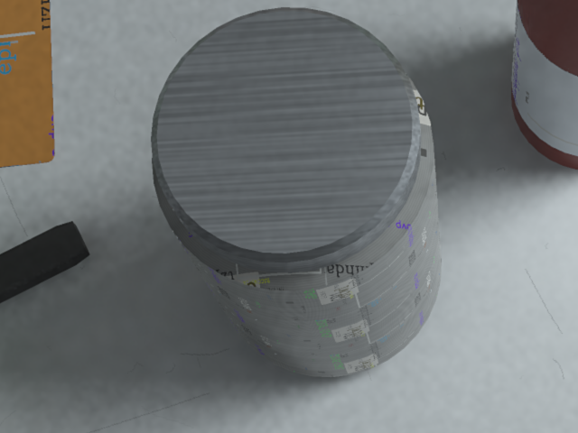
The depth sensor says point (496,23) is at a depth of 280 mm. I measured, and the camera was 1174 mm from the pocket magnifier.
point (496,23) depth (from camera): 280 mm
